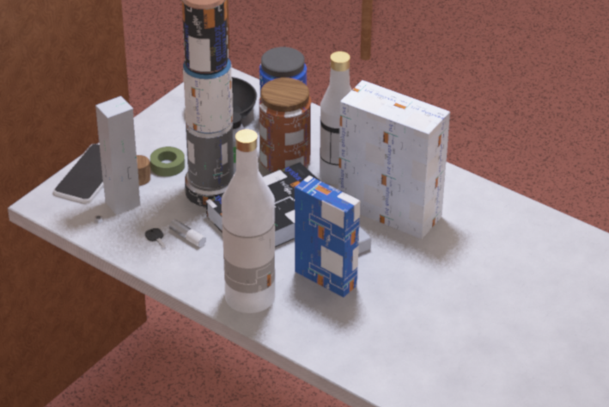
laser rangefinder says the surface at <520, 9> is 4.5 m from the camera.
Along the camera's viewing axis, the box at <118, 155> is 2.49 m out.
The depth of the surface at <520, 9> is 4.5 m.
